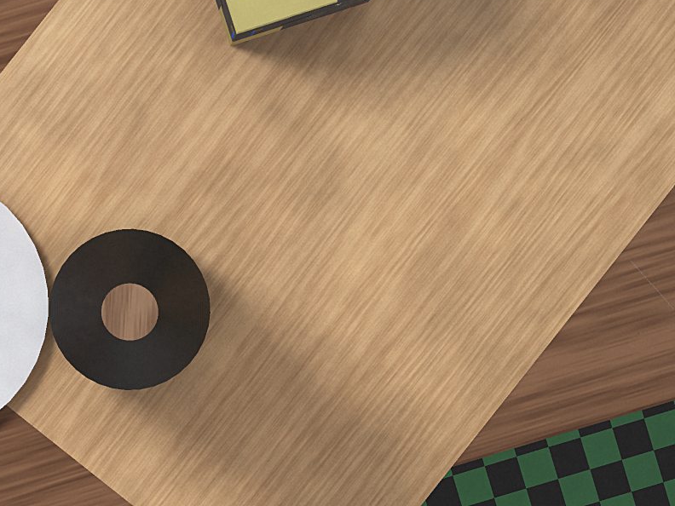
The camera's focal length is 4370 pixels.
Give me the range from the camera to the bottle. The distance between the lens and the bottle is 2.3 metres.
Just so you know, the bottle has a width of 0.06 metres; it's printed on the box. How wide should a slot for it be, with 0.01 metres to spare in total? That comes to 0.07 metres.
